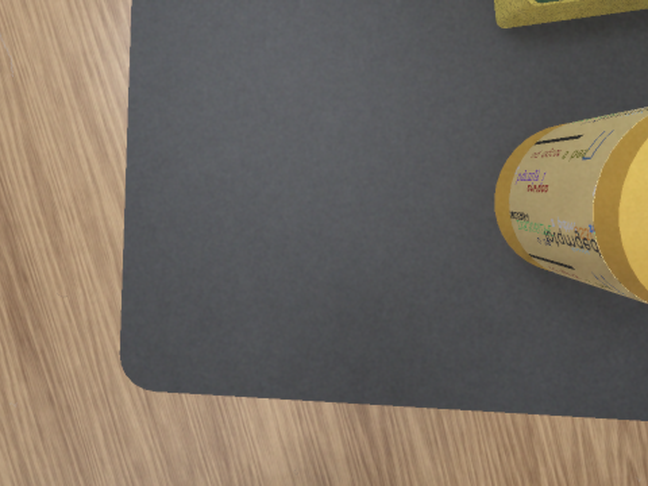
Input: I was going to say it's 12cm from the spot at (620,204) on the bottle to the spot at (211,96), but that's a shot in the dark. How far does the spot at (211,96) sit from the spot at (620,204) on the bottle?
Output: 15cm.
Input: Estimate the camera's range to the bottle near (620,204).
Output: 15cm.
